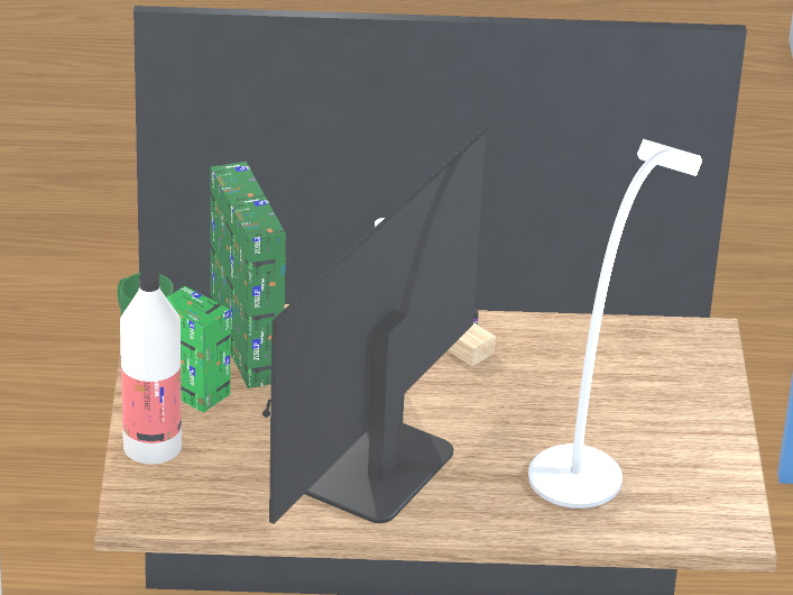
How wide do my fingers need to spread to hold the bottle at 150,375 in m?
0.09
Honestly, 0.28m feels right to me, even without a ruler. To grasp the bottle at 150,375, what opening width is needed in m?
0.09
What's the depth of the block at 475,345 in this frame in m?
4.35
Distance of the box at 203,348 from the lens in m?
4.18
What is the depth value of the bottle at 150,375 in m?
4.05
